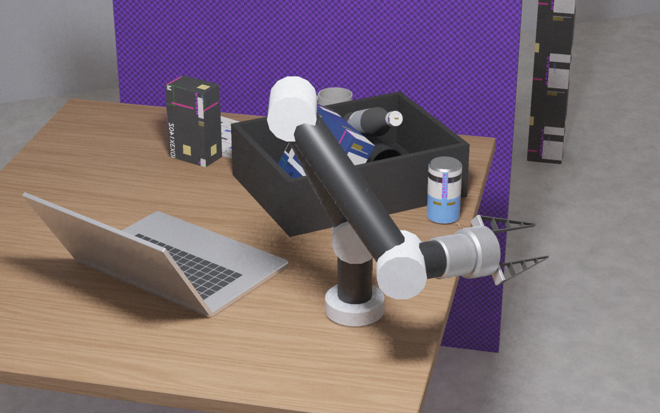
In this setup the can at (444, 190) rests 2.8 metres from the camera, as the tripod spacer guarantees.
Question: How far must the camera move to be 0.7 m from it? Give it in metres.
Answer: That comes to 2.1 m.

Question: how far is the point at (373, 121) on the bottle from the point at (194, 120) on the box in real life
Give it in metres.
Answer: It comes to 0.4 m.

